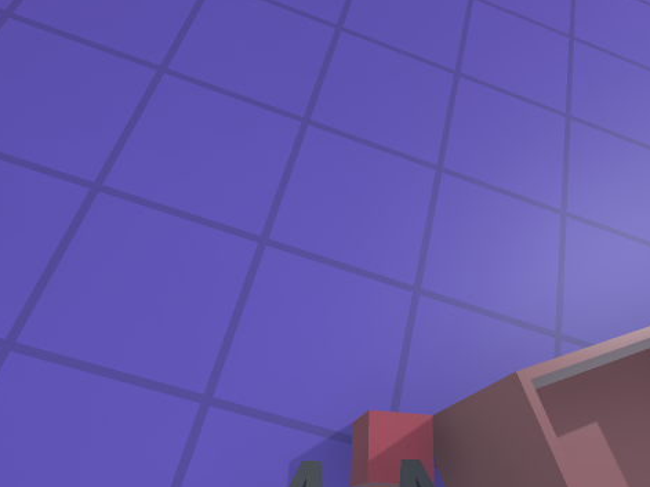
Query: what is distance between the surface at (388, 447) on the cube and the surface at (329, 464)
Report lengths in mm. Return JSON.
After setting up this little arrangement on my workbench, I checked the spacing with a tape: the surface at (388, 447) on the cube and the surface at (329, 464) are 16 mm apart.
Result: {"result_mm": 16}
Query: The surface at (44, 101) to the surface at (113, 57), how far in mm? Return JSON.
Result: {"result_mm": 22}
